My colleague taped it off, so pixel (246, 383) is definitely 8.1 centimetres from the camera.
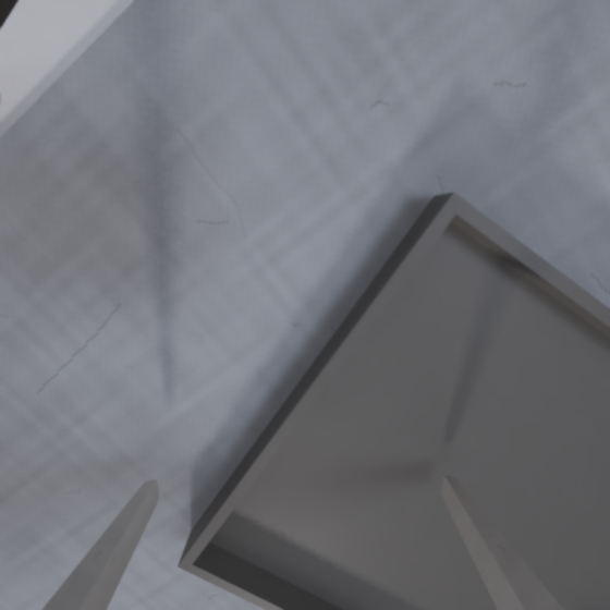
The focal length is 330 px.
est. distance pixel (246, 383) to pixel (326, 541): 5 centimetres.
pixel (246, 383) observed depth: 8.1 centimetres.
